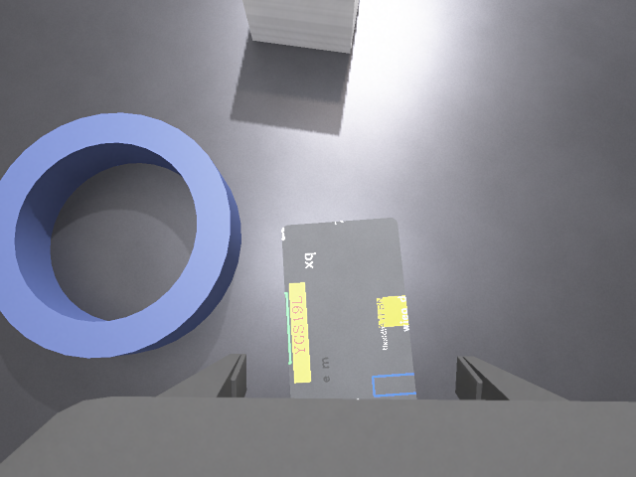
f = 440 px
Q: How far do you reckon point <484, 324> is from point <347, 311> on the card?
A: 6.1 centimeters
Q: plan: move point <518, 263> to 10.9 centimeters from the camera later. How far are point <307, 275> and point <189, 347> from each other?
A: 6.1 centimeters
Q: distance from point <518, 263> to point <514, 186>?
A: 3.7 centimeters
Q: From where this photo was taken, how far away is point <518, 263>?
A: 20 centimeters
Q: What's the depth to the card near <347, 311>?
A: 19.7 centimeters
